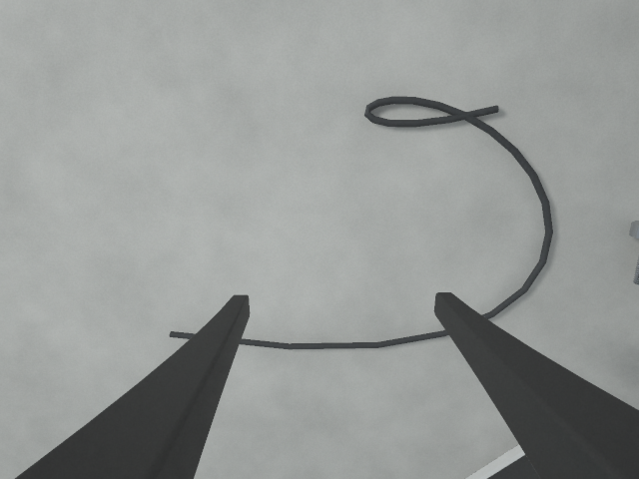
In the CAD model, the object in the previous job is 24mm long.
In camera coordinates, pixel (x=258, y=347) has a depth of 218mm.
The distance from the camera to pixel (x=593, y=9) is 164mm.
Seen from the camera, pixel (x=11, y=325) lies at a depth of 215mm.
